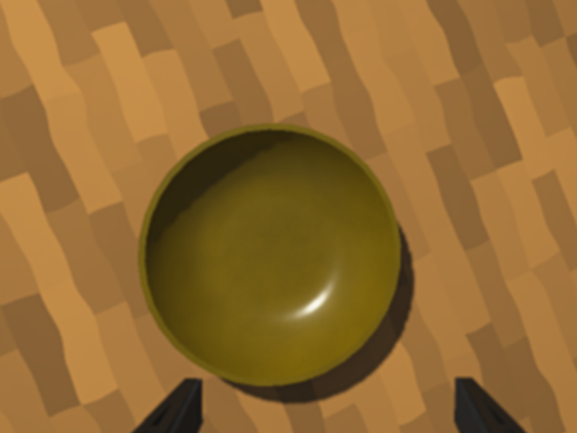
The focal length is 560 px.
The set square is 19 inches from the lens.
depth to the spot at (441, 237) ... 12 inches
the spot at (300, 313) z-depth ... 11.6 inches
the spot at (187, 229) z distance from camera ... 11.2 inches
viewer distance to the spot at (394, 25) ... 11.8 inches
